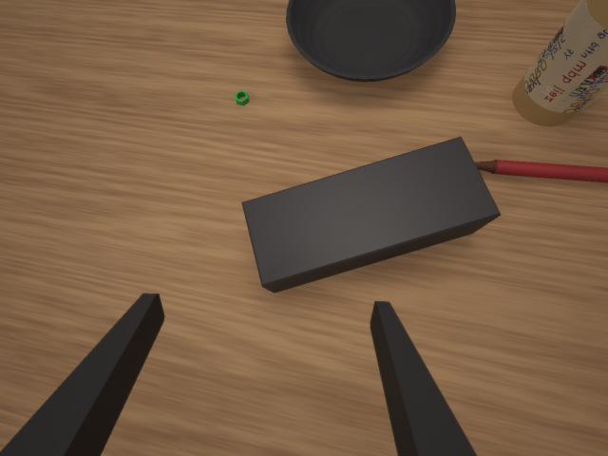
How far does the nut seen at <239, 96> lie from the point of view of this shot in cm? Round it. Roughly 24 cm
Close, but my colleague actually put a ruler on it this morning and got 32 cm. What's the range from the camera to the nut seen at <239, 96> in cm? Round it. 32 cm
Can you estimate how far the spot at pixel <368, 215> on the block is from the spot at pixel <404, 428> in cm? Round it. Roughly 13 cm
